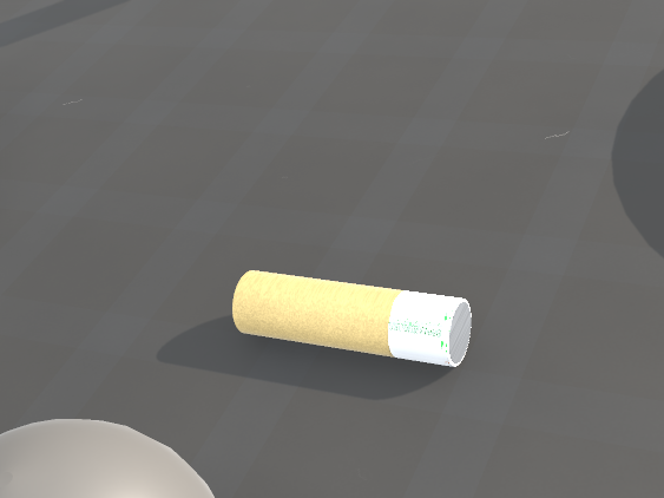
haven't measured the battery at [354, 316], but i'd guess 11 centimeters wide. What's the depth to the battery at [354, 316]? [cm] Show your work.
Actual size ≈ 1.7 cm
Opposite edges: (346, 348), (356, 285)
Size in pixels = √((356 - 346)² + (348 - 285)²) = 64 px
Focal length ≈ 1100 px
Distance = focal length × actual size / size in pixels = 1100 × 1.7 / 64 = 29.2 cm
